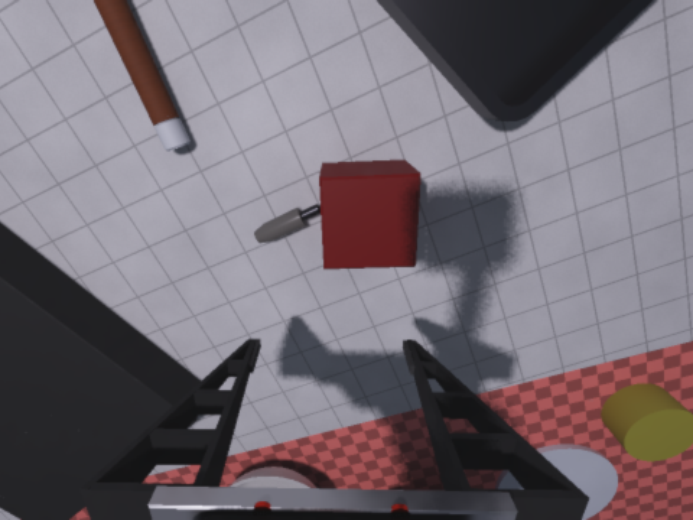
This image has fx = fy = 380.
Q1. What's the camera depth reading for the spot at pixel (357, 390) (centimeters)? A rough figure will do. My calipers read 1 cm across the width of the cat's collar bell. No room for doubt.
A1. 26 cm

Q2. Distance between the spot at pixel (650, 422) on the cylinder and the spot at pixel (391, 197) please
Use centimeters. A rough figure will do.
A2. 22 cm

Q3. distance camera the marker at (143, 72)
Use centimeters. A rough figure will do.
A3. 17 cm

